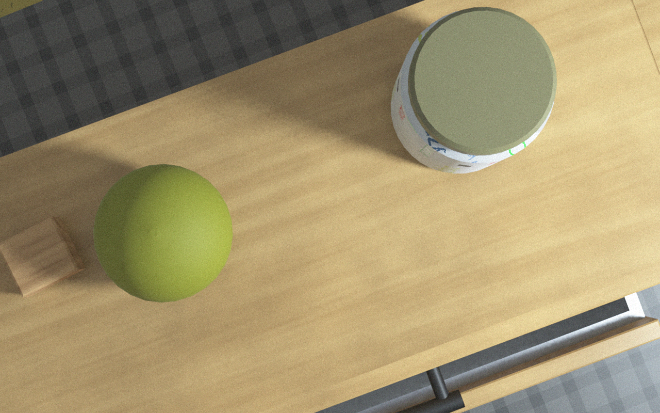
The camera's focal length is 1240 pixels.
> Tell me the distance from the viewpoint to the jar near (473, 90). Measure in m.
0.522
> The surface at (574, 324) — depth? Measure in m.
0.856
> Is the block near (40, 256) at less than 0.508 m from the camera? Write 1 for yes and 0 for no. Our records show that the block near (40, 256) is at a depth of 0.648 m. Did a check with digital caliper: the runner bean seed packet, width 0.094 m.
0
